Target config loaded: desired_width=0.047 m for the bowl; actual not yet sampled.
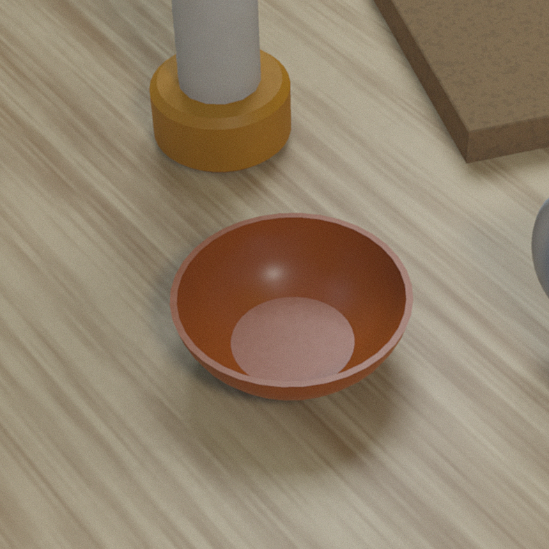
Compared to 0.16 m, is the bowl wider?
nope
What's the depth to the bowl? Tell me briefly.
Approximately 0.678 m.
